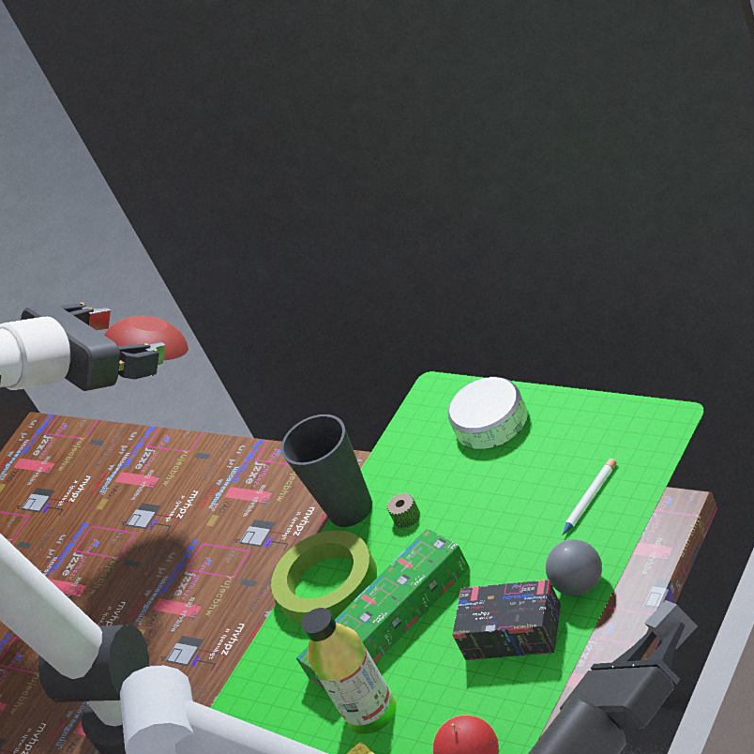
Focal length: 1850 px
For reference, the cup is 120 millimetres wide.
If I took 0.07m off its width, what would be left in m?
Going by the figure you gave, it's 0.05m.
